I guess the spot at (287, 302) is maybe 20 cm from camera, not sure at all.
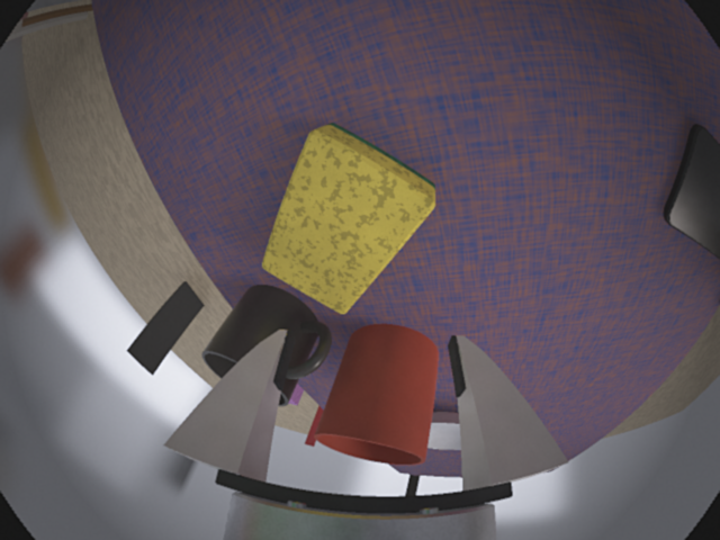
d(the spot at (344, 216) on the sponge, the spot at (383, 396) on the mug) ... 12 cm
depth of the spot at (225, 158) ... 16 cm
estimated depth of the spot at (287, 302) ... 22 cm
